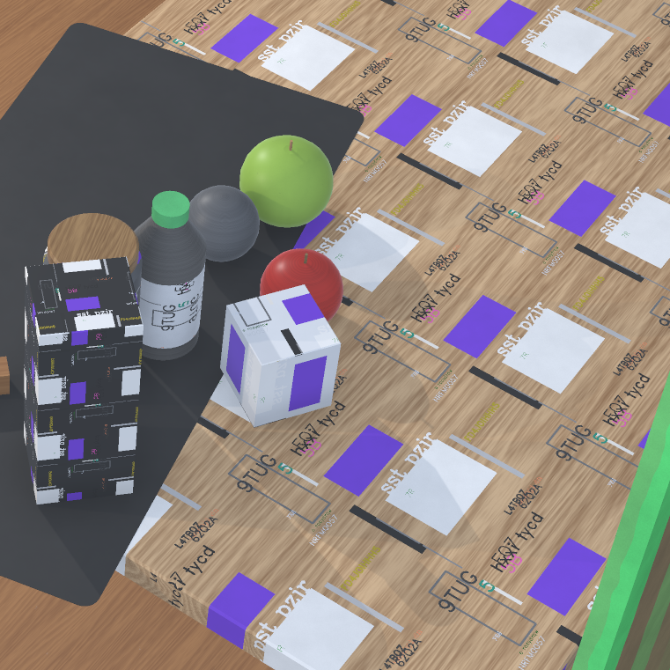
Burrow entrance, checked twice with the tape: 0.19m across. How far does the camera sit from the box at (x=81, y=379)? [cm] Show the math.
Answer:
Physical span ≈ 9.0 cm
Opposite edges: (25, 380), (139, 381)
Span in the image = √((139 - 25)² + (381 - 380)²) = 114 px
Focal length ≈ 2160 px
Distance from the camera = focal length × physical span / span in the image = 2160 × 9.0 / 114 = 170.5 cm
